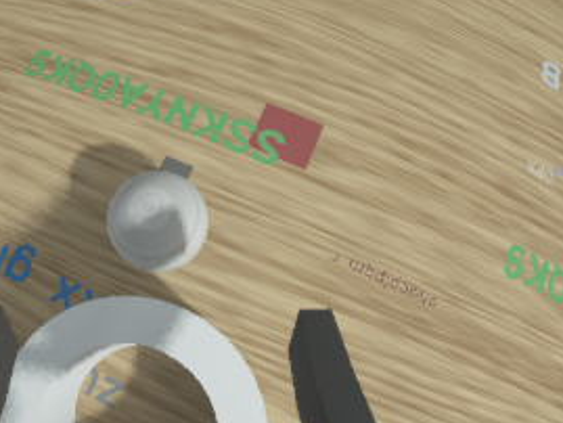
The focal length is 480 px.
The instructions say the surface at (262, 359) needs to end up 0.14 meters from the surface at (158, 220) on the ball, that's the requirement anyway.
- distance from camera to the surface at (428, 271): 0.248 meters
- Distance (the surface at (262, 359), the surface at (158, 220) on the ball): 0.087 meters
